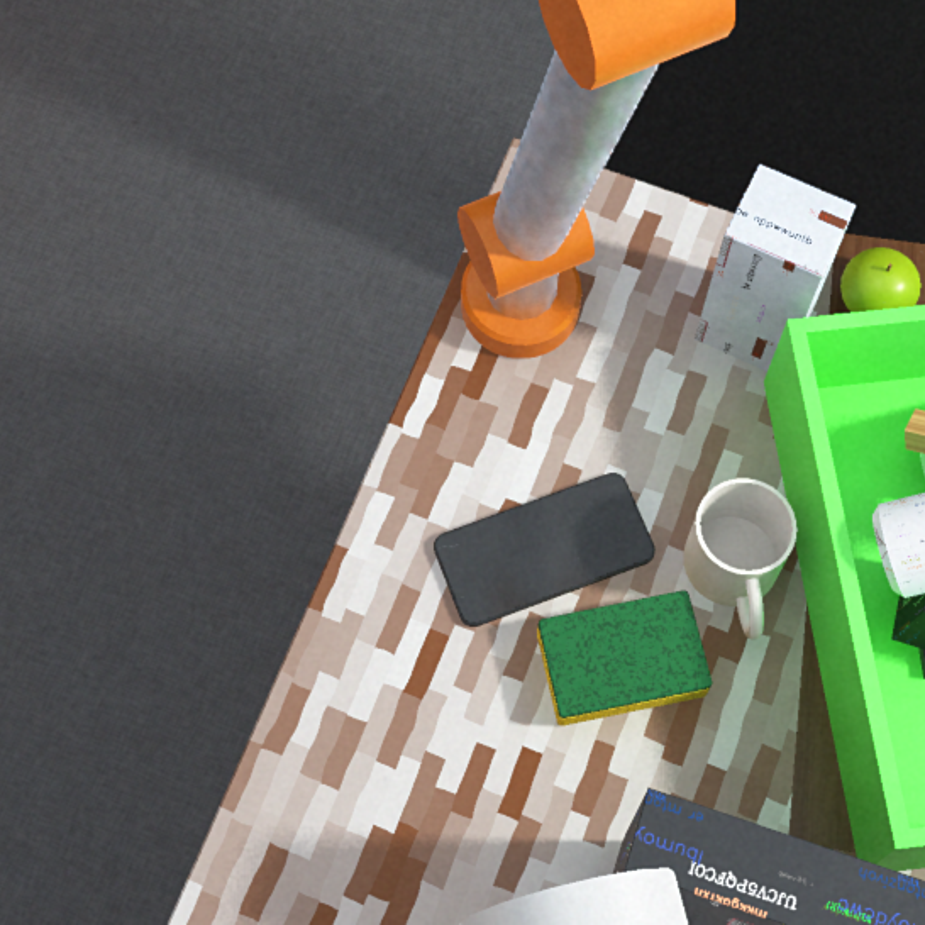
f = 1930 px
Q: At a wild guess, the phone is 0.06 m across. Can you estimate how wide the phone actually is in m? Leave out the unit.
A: 0.08
